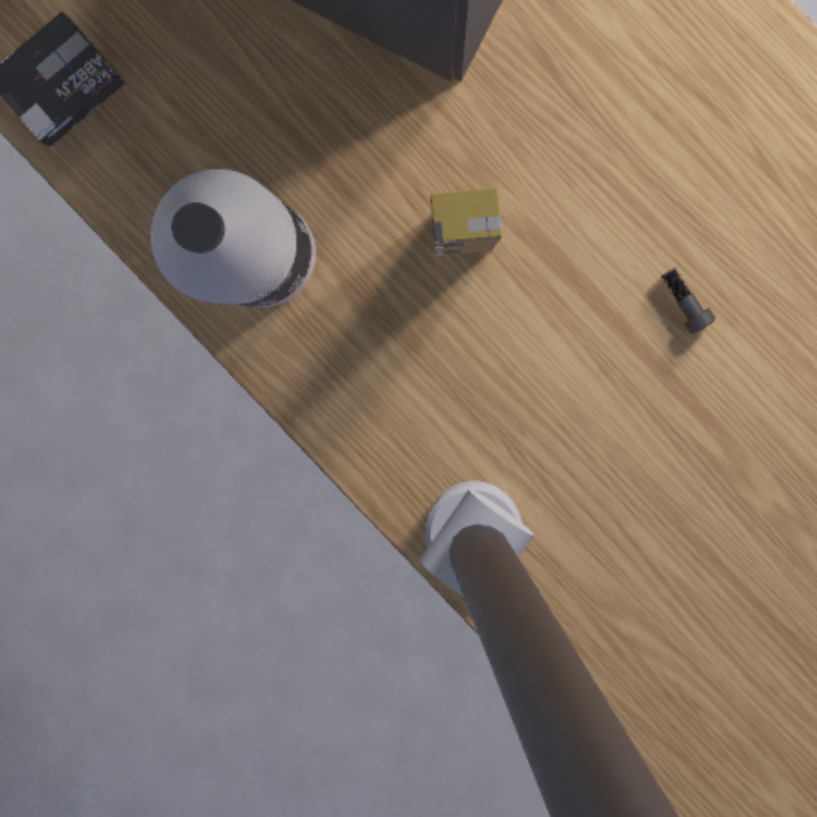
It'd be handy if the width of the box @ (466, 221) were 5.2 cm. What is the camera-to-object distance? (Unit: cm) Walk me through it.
Actual size: about 4.6 cm
Edges: (432, 224), (498, 218)
Size in pixels = sqrt((498 - 432)^2 + (224 - 218)^2) = 66 px
Focal length: about 1370 px
Distance = focal length * actual size / size in pixels = 1370 * 4.6 / 66 = 95.5 cm
